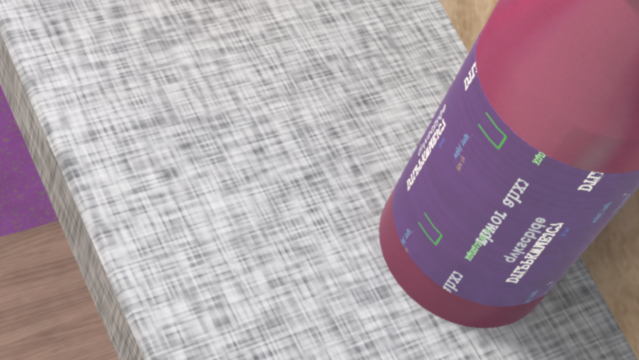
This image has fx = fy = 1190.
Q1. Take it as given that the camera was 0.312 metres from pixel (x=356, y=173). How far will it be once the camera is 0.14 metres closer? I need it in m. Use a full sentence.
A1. That would be 0.172 metres.

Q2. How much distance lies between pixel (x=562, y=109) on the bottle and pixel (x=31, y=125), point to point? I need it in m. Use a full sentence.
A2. A string stretched from pixel (x=562, y=109) on the bottle to pixel (x=31, y=125) would measure 0.143 metres.

